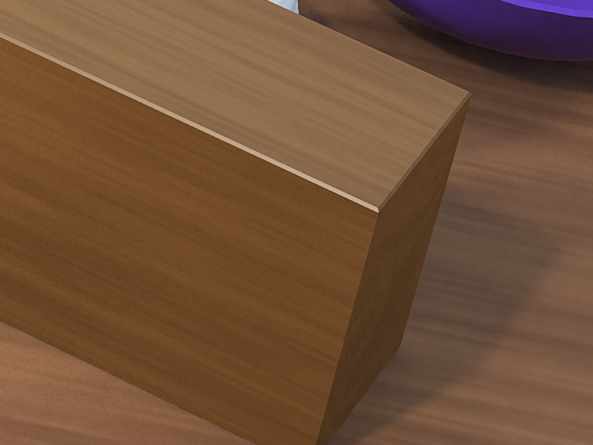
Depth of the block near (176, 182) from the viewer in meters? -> 0.888 meters.
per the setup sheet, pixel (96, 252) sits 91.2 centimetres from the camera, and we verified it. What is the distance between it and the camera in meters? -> 0.912 meters.
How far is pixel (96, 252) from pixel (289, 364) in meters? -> 0.054 meters.
